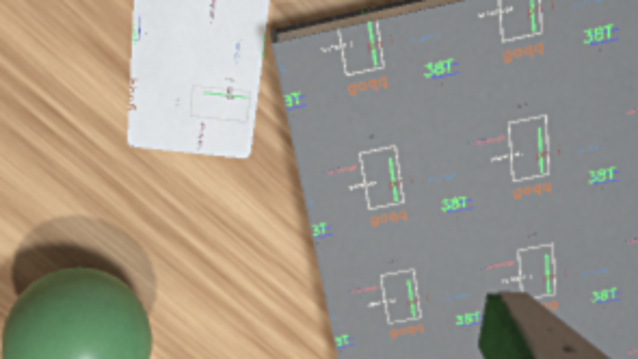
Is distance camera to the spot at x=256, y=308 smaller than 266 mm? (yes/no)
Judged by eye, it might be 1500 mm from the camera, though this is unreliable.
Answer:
No
